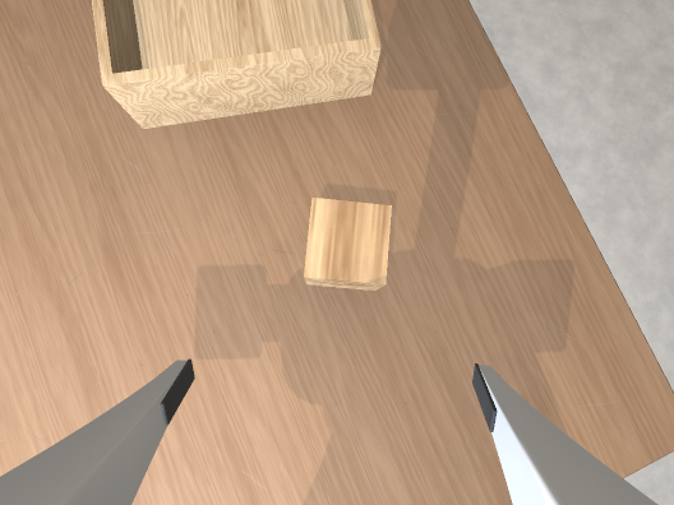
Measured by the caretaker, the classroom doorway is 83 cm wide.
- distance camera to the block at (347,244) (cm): 22
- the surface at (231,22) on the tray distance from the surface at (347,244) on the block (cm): 18
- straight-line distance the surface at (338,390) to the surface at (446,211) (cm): 13
